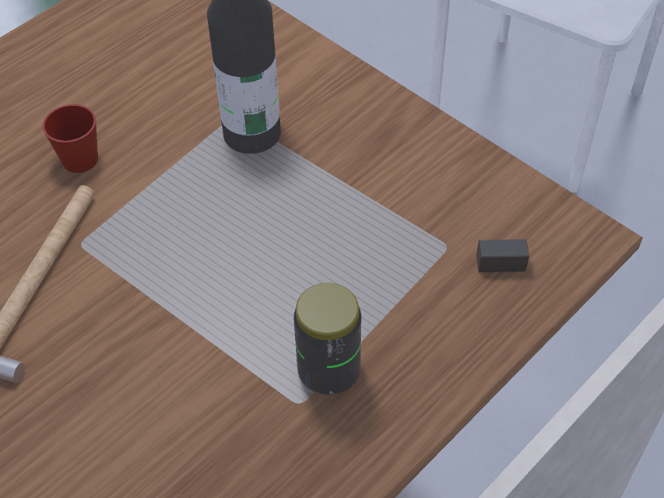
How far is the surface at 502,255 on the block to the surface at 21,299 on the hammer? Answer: Estimated: 64 cm.
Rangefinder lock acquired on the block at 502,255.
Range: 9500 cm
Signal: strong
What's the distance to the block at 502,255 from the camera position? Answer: I think there's been a mix-up: it looks like 138.5 cm, not 9500 cm.
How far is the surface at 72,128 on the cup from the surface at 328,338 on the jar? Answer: roughly 58.2 cm
